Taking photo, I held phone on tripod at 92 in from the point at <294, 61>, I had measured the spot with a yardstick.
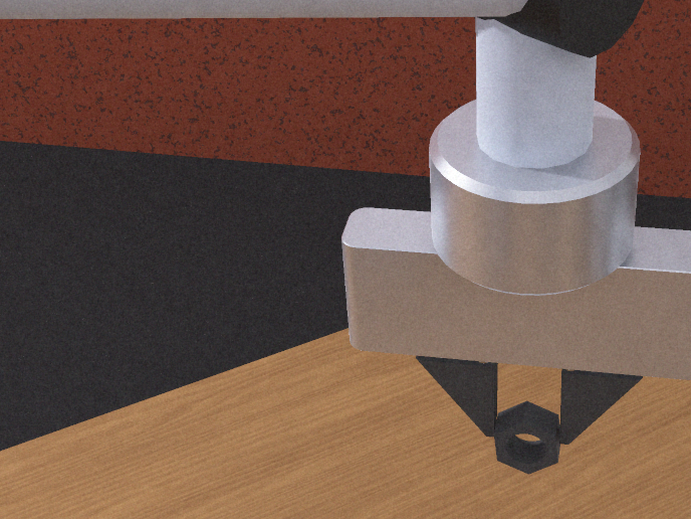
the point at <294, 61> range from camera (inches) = 92
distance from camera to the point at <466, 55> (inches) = 90.1
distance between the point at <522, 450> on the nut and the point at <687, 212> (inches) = 73.9
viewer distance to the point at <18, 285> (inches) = 82.6
